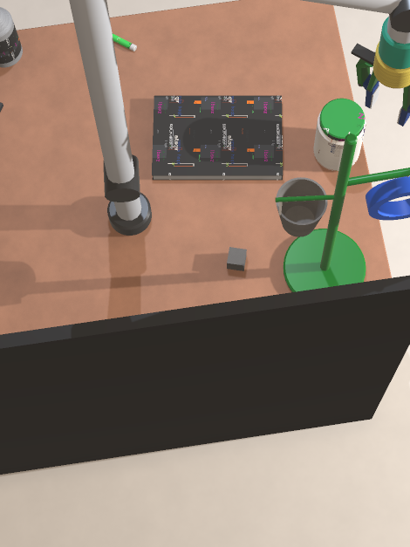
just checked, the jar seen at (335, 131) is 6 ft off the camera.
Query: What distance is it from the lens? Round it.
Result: 6 ft
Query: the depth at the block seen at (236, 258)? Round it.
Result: 6 ft
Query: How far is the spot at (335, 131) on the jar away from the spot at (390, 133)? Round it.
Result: 3 ft
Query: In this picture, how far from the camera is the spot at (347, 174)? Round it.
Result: 5 ft
